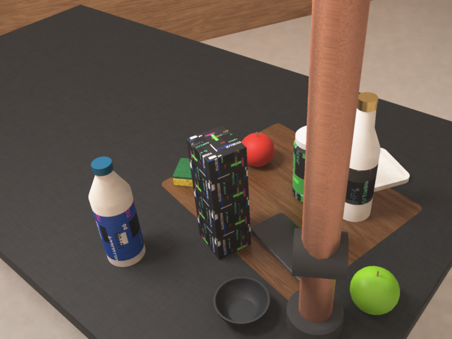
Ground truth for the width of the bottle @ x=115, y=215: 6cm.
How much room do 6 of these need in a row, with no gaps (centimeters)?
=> 36 centimetres
